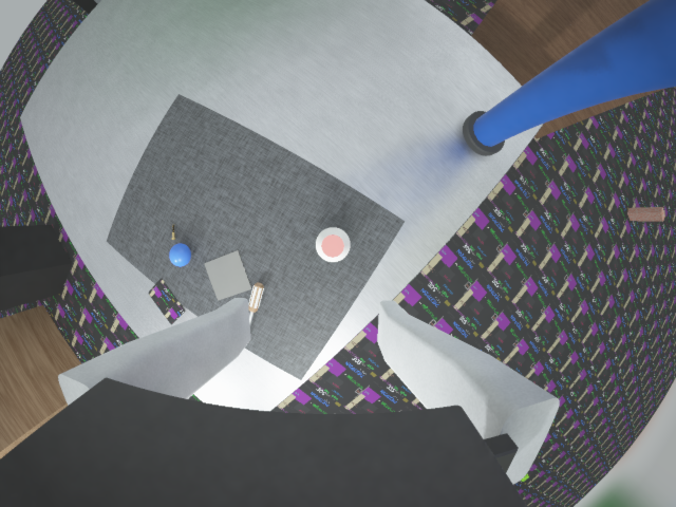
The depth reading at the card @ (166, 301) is 19 in.
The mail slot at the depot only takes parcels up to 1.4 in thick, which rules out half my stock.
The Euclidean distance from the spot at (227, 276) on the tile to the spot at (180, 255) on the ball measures 4 in.
